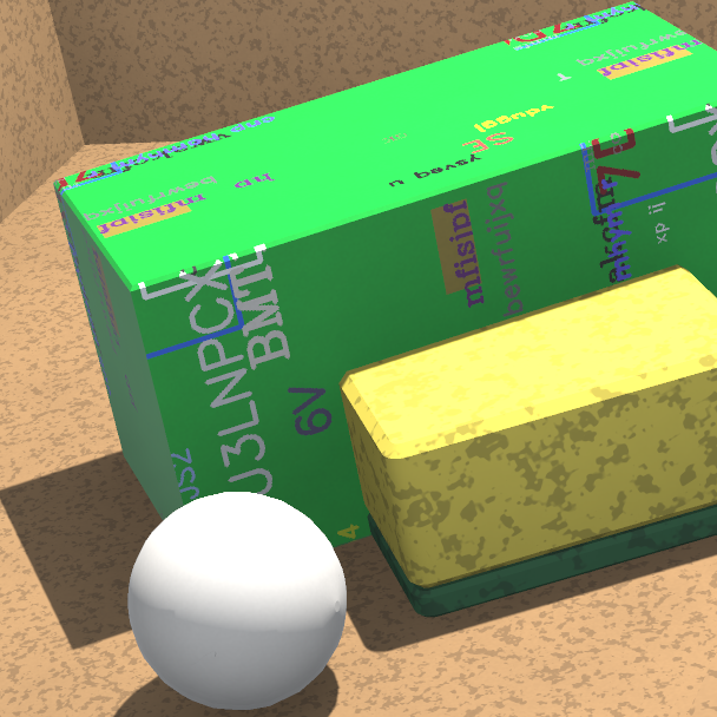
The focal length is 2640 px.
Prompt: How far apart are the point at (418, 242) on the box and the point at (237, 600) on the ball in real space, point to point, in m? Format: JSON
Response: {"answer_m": 0.09}

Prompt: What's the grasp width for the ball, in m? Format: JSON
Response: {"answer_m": 0.04}

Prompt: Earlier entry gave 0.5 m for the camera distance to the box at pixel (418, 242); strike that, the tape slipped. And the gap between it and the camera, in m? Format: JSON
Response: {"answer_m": 0.51}

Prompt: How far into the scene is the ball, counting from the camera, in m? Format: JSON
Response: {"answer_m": 0.46}

